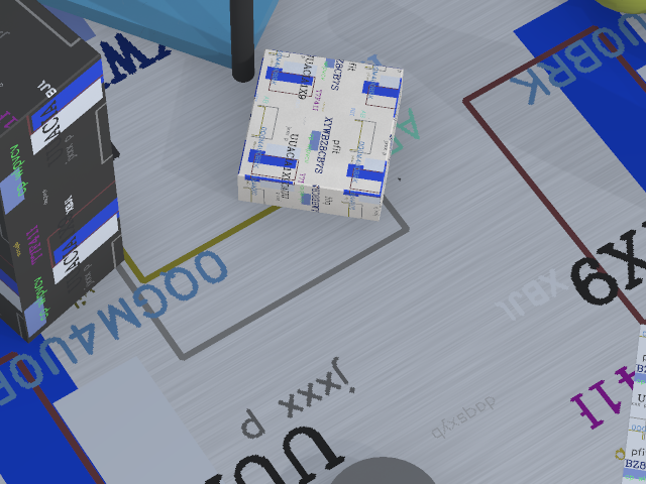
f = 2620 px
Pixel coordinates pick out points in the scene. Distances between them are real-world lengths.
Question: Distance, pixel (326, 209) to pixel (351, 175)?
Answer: 0.1 ft

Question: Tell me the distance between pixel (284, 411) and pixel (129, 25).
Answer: 0.8 ft

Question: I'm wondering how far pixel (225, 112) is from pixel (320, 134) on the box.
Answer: 0.2 ft

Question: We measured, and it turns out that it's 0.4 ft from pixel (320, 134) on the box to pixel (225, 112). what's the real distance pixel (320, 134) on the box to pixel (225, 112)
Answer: 0.4 ft

